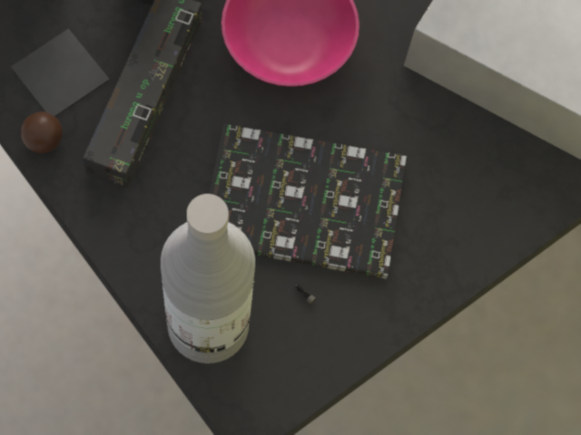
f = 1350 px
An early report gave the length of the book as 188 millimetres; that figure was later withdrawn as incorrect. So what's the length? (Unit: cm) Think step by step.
Depth ≈ 128.9 cm
Edge pixels: (211, 184), (396, 217)
Size in pixels = √((396 − 211)² + (217 − 184)²) = 188 px
Physical size = depth × size in pixels ÷ focal length = 128.9 × 188 ÷ 1350 = 18.0 cm
